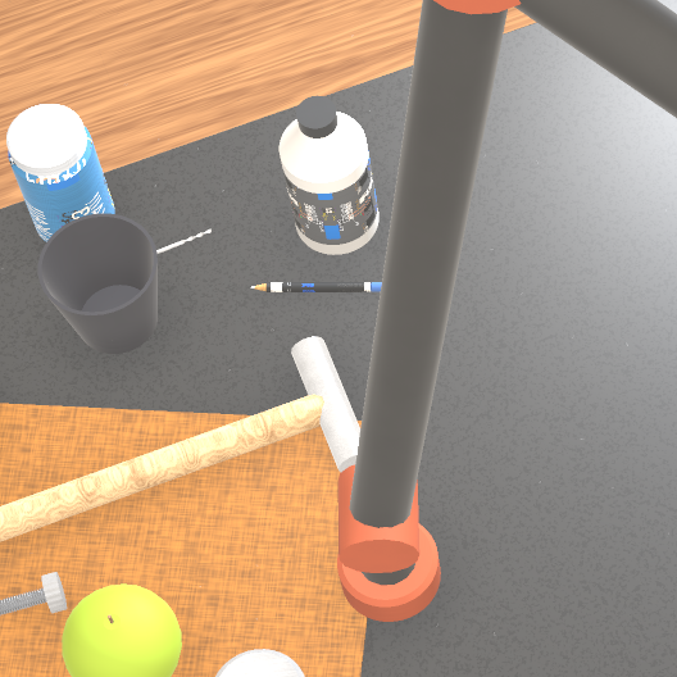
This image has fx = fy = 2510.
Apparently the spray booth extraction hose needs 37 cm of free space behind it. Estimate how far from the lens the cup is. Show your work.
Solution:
Actual size ≈ 9.4 cm
Edge pixels: (40, 283), (157, 283)
Size in the image = 157 - 40 = 117 px
Depth = focal length × actual size / size in the image = 2510 × 9.4 / 117 = 201.7 cm
